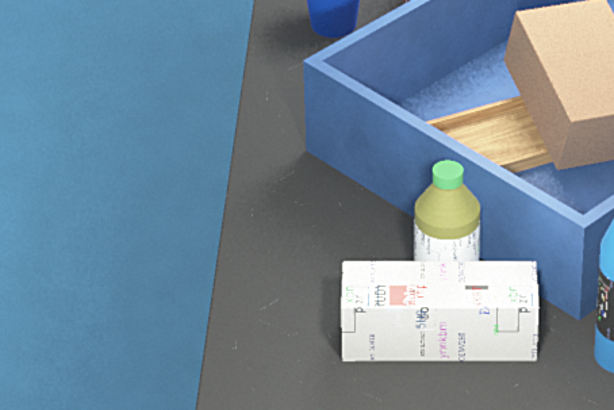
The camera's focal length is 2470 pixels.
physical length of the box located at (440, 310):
0.6 ft
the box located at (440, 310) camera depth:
7.8 ft
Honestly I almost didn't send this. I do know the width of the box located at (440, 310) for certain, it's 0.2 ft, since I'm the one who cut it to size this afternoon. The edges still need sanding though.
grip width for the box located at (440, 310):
0.2 ft
